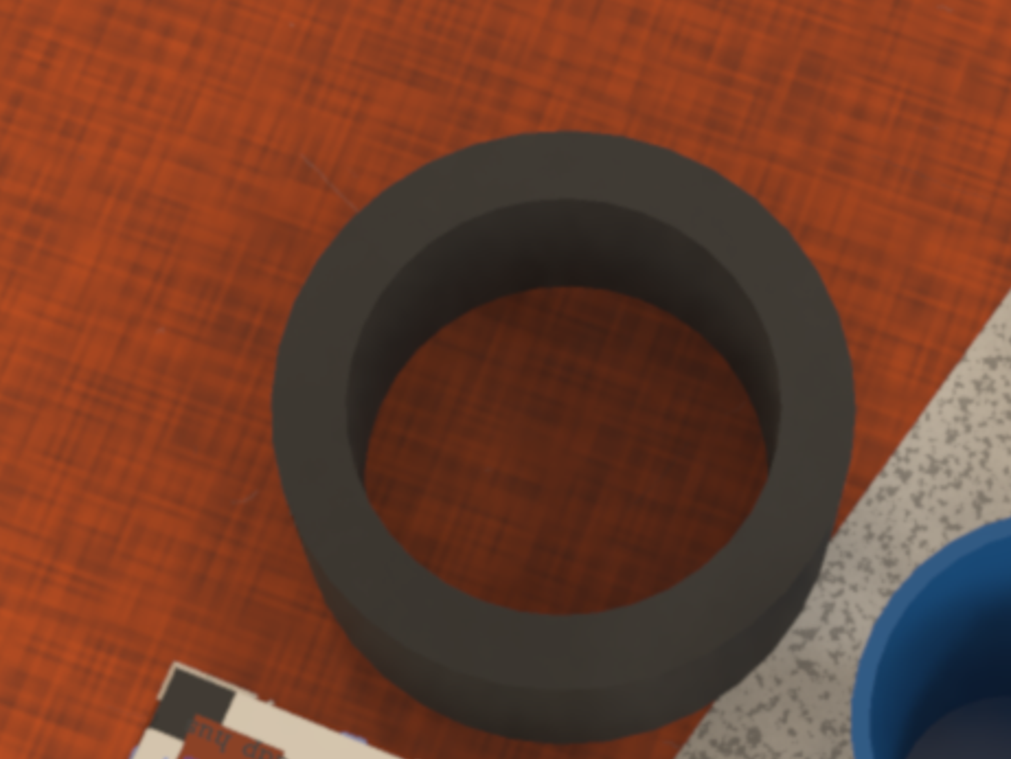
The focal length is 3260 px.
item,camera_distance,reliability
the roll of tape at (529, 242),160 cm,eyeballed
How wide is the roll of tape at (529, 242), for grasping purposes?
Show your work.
Depth ≈ 56.5 cm
Edges: (278, 358), (836, 511)
Size in pixels = √((836 - 278)² + (511 - 358)²) = 579 px
Physical size = depth · size in pixels / focal length = 56.5 · 579 / 3260 = 10.0 cm
